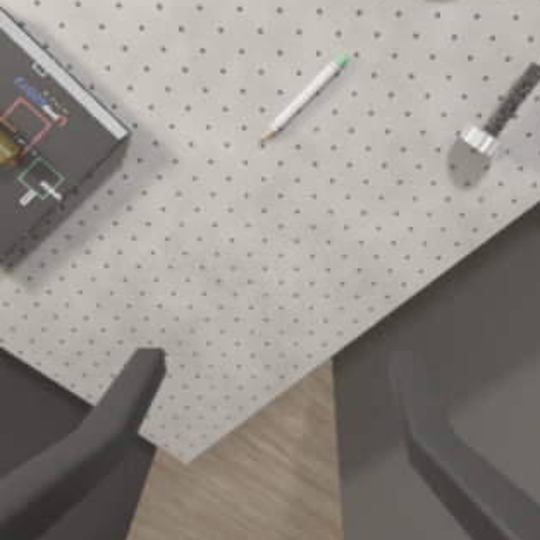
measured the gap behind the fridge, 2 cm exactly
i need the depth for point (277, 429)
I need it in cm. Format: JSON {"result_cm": 151.7}
